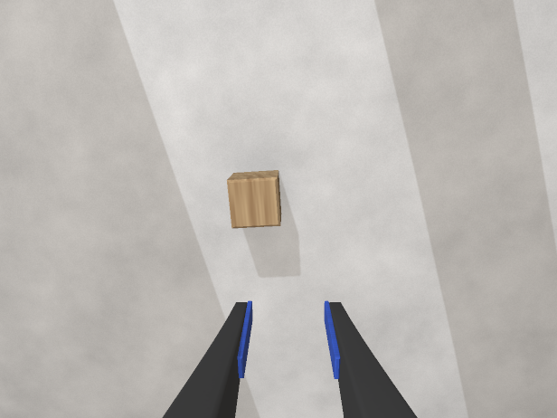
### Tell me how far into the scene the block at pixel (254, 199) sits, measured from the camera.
8 inches

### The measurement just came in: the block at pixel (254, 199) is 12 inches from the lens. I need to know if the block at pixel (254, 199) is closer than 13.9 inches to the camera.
yes

